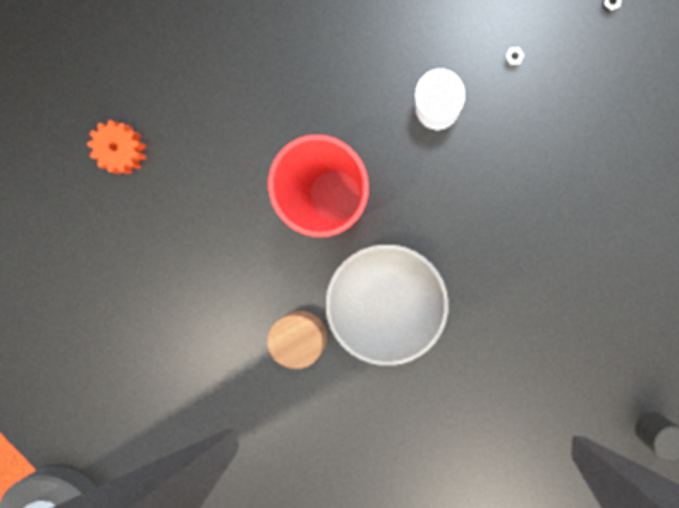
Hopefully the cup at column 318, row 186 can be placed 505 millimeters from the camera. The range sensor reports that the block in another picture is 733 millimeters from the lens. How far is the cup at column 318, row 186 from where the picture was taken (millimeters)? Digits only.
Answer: 420
